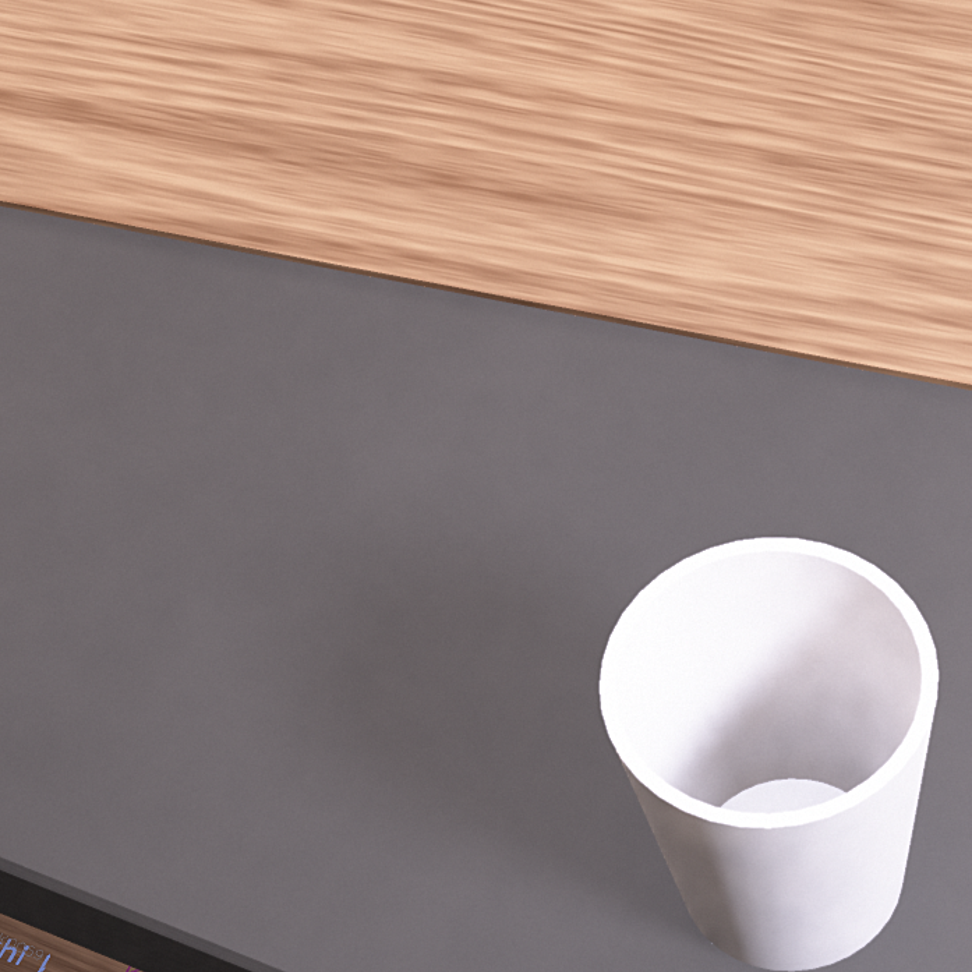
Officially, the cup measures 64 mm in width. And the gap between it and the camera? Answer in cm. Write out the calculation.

Real size = 6.4 cm (as stated)
Opposite edges: (645, 812), (937, 681)
Size in pixels = √((937 − 645)² + (812 − 681)²) = 320 px
Focal length ≈ 5210 px
Depth = focal length × real size ÷ size in pixels = 5210 × 6.4 ÷ 320 = 104.2 cm
